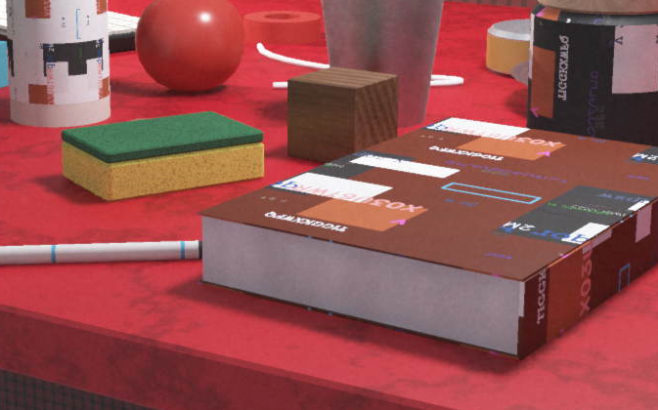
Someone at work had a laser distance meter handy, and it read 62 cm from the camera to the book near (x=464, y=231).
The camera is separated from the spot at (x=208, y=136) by 80 cm.
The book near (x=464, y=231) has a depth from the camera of 62 cm.
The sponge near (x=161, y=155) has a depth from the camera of 78 cm.
